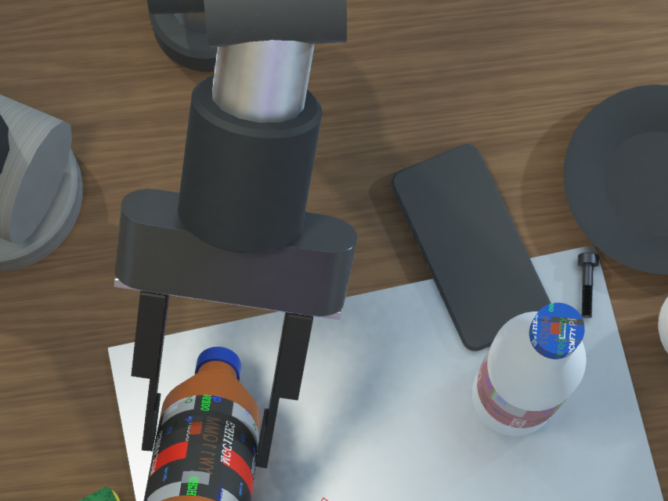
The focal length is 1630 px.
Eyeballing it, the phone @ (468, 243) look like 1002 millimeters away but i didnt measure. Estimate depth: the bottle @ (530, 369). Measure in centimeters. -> 98.7 centimetres
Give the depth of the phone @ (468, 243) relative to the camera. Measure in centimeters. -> 117.8 centimetres
